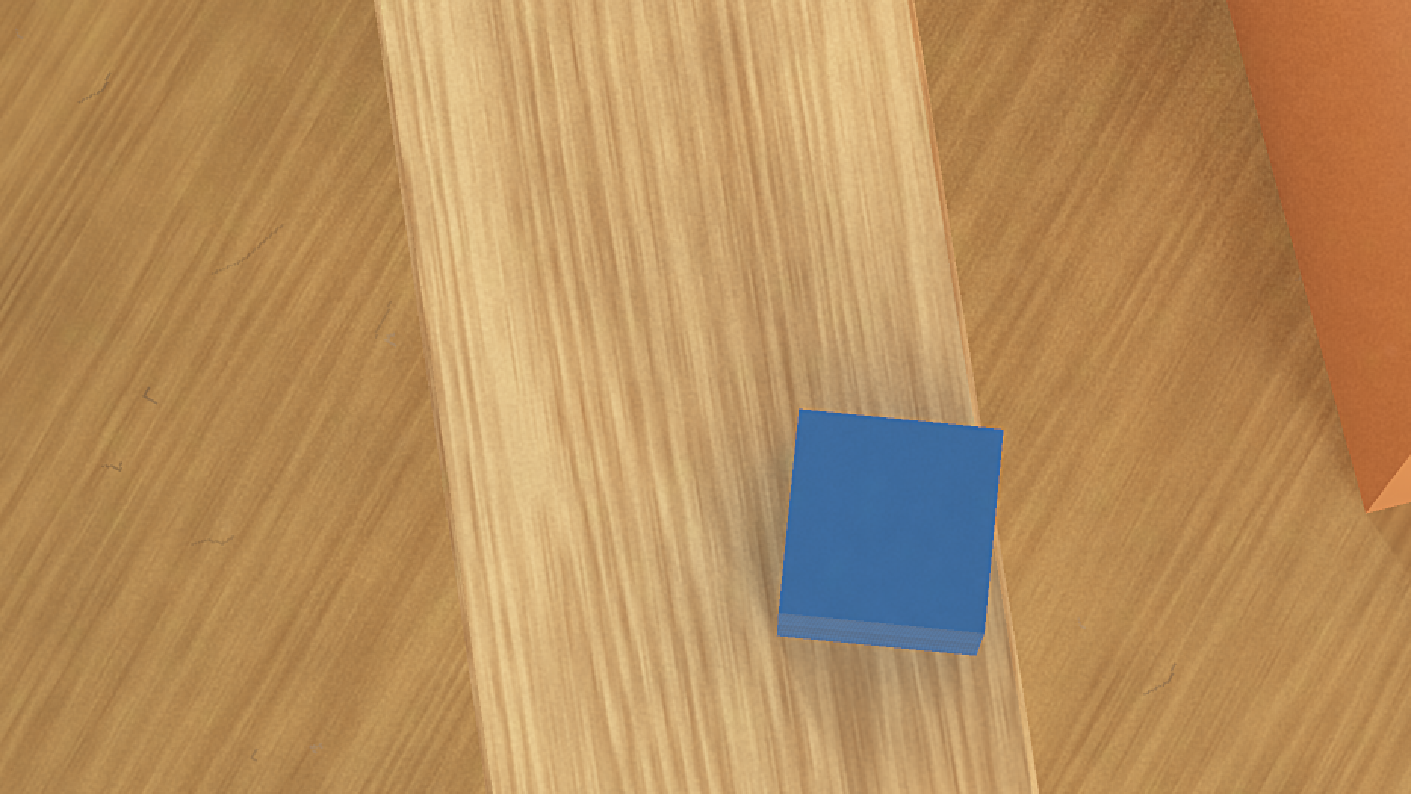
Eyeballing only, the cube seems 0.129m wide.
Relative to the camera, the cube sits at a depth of 0.898m.
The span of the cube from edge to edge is 0.029m.
